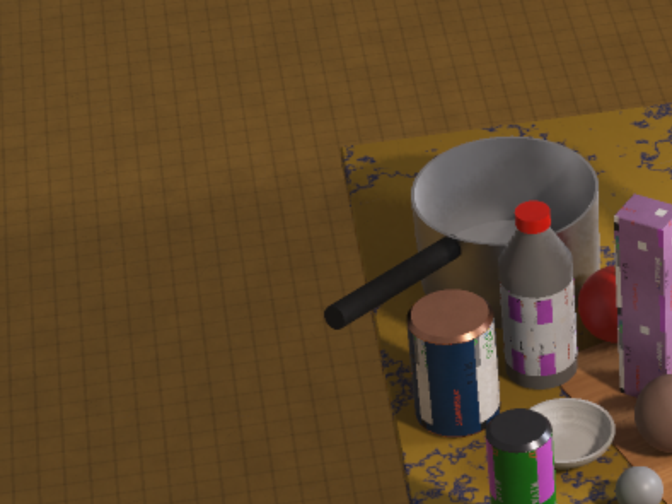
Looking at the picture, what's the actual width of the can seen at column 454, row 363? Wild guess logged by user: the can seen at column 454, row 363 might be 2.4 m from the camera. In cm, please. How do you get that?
Depth ≈ 234.6 cm
Endpoints: (411, 366), (494, 360)
Span in the image = √((494 - 411)² + (366 - 360)²) = 83 px
Focal length ≈ 2770 px
True span = depth × span in the image / focal length = 234.6 × 83 / 2770 = 7.0 cm
